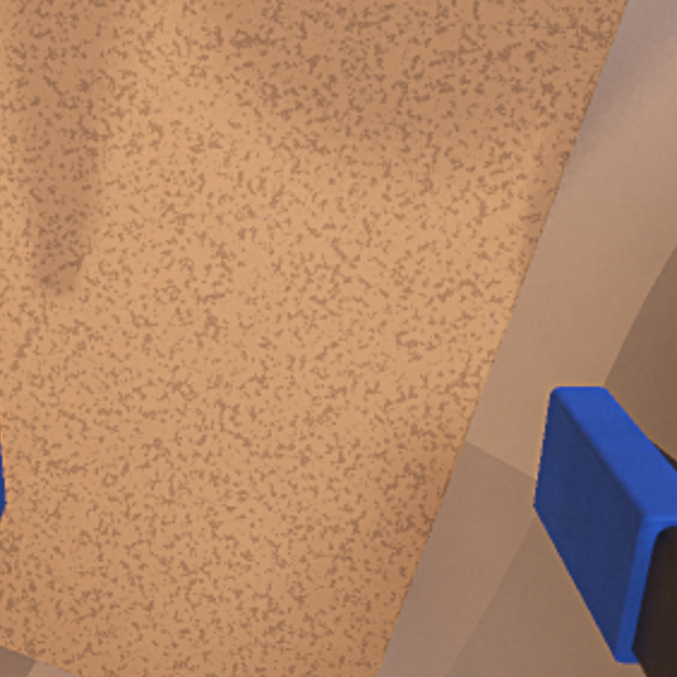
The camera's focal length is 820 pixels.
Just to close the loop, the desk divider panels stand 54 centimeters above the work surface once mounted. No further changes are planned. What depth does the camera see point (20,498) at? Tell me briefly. 15 centimeters or so.
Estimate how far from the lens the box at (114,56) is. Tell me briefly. The box at (114,56) sits about 13 centimeters away.
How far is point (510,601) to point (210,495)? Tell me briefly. Just about 7 centimeters.
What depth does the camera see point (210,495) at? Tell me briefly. 15 centimeters.
